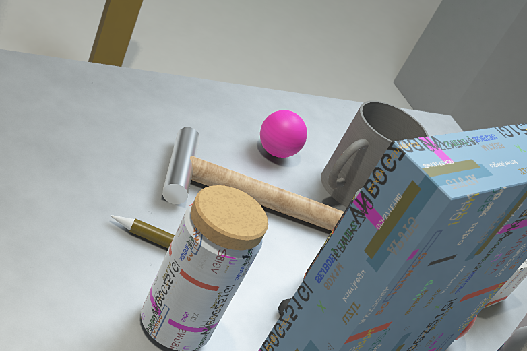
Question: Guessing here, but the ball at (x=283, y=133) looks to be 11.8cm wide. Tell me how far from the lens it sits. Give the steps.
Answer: Real size ≈ 5.5 cm
Edges: (262, 123), (304, 144)
Size in the image = √((304 − 262)² + (144 − 123)²) = 47 px
Focal length ≈ 780 px
Depth = focal length × real size ÷ size in the image = 780 × 5.5 ÷ 47 = 91.3 cm
